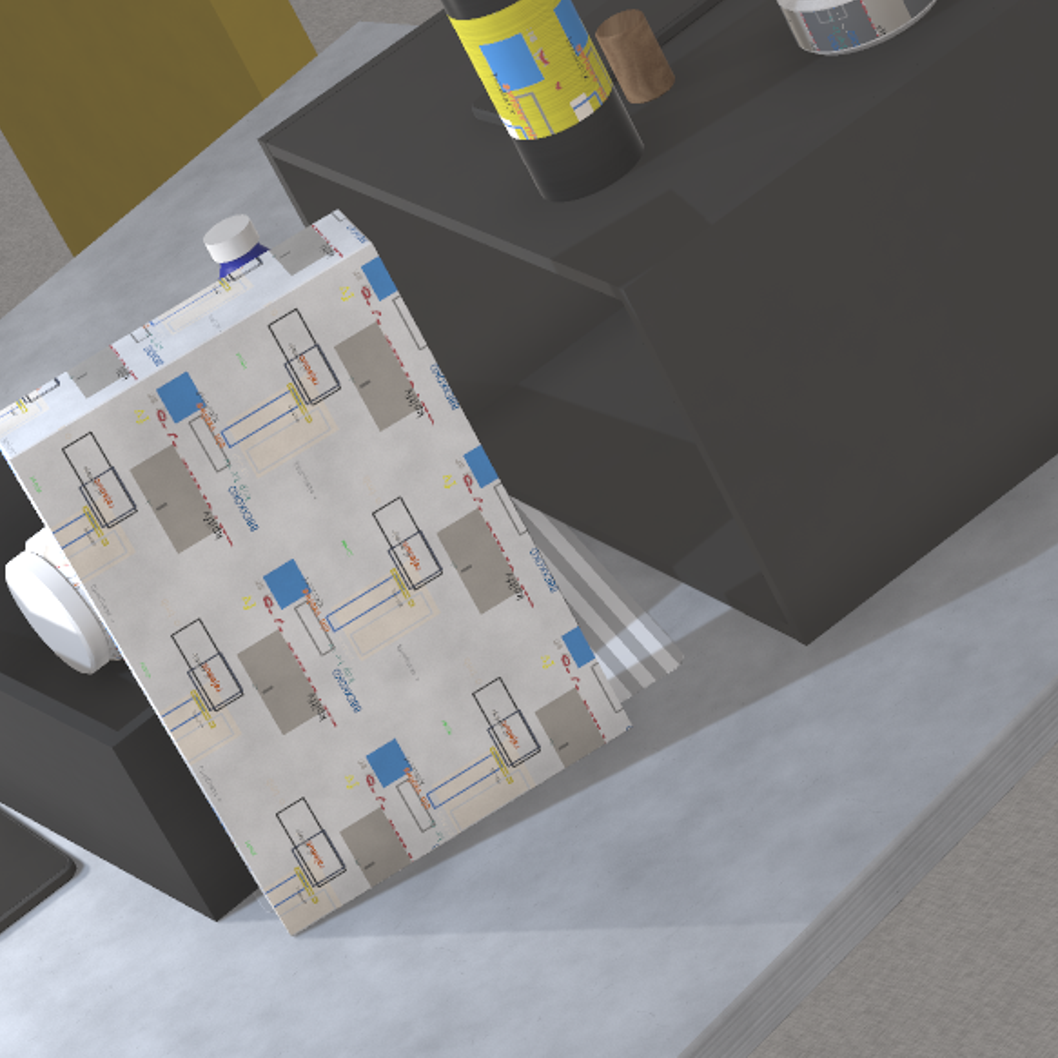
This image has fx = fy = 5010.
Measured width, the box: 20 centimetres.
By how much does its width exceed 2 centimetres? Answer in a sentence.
Going by the figure you gave, it's 18 centimetres.
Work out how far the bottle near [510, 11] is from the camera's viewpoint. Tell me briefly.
Depth: 246 centimetres.
